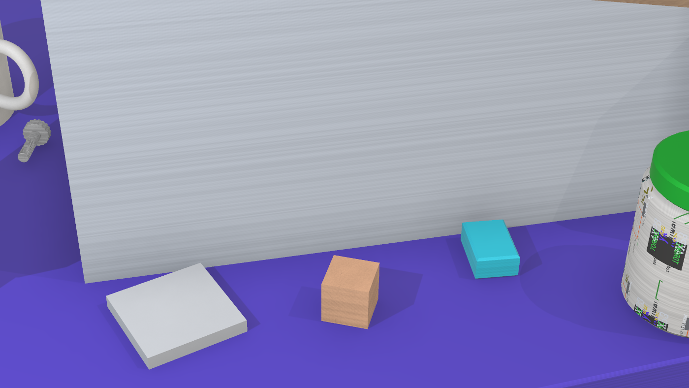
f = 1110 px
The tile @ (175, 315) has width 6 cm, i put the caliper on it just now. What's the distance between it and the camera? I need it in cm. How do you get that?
Real size: about 6.0 cm (as stated)
Edges: (125, 333), (226, 294)
Apparent size = sqrt((226 - 125)^2 + (333 - 294)^2) = 108 px
Depth = focal length * real size / apparent size = 1110 * 6.0 / 108 = 61.7 cm
